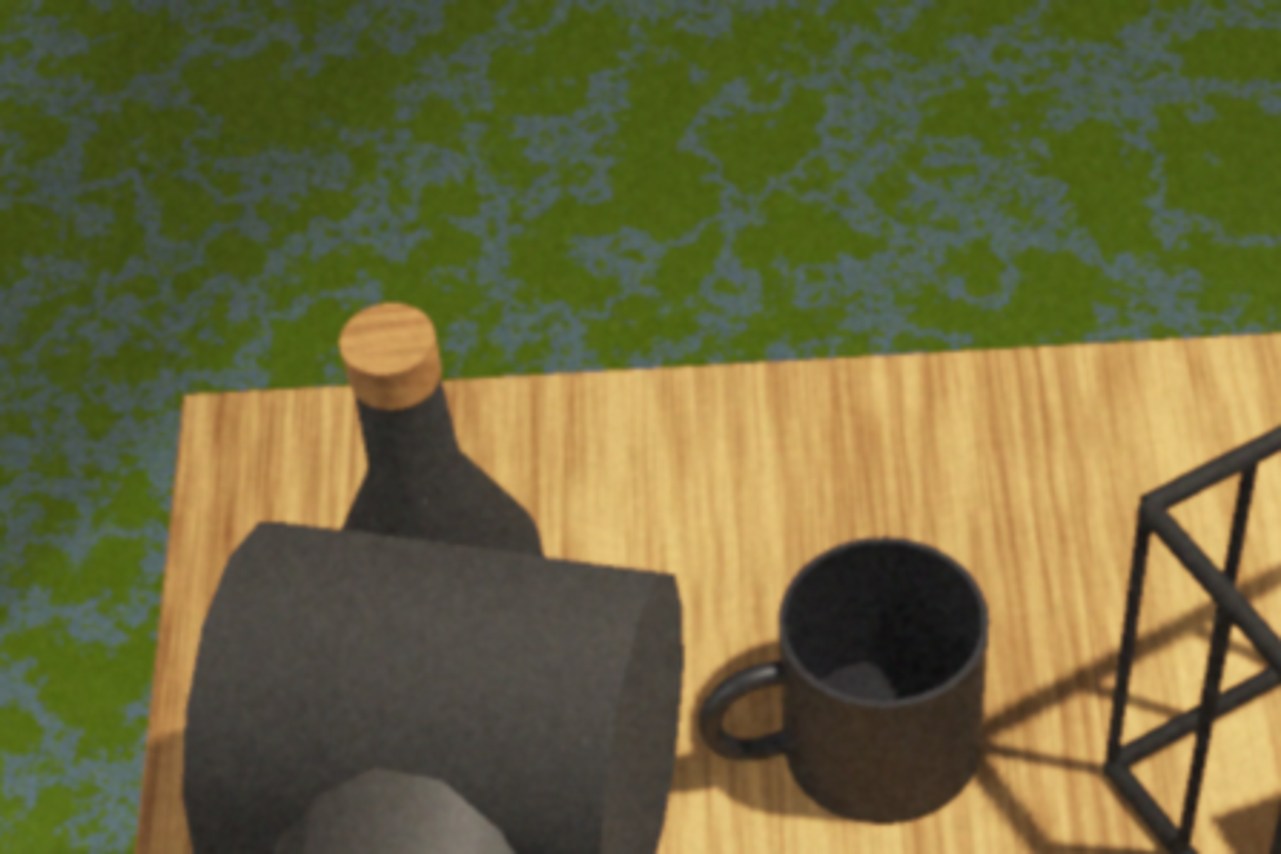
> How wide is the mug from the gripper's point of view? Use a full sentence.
In reality, the mug is 92 millimeters wide.
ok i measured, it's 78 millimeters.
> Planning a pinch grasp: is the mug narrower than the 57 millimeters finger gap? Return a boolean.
false
